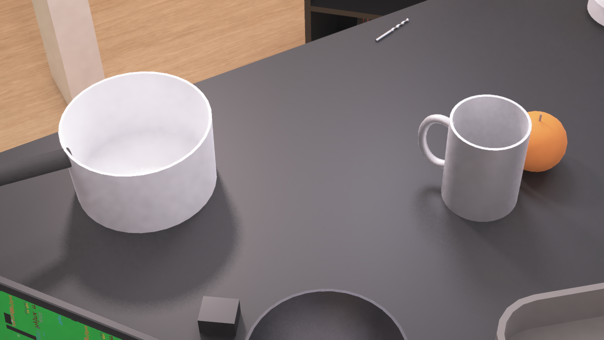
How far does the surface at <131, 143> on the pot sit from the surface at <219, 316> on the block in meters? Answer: The surface at <219, 316> on the block and the surface at <131, 143> on the pot are 0.299 meters apart.
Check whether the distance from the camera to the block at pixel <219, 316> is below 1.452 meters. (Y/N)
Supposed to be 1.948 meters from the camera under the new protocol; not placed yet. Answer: Y
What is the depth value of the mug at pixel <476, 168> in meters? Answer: The depth of the mug at pixel <476, 168> is 1.052 meters.
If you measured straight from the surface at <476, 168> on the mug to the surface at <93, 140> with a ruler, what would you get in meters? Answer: The segment joining the surface at <476, 168> on the mug and the surface at <93, 140> has a length of 0.456 meters.
